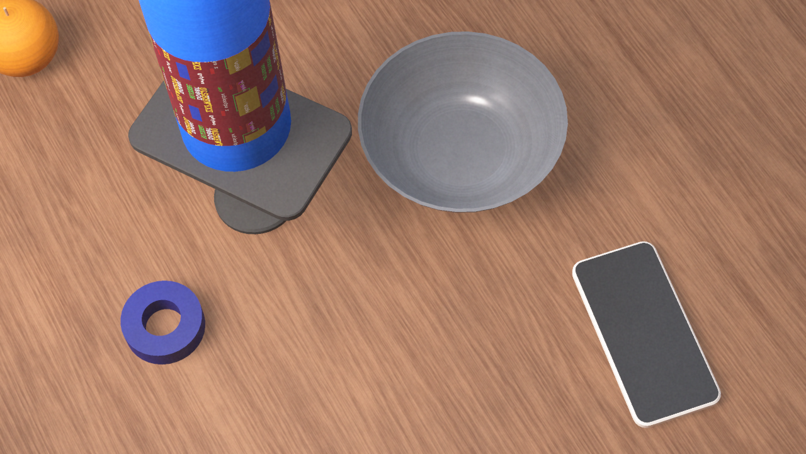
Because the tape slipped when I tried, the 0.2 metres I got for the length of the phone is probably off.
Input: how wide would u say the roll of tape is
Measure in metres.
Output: 0.07 metres
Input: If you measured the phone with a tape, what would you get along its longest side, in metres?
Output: 0.15 metres
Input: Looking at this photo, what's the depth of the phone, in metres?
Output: 1.21 metres
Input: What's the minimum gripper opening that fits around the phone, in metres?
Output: 0.07 metres
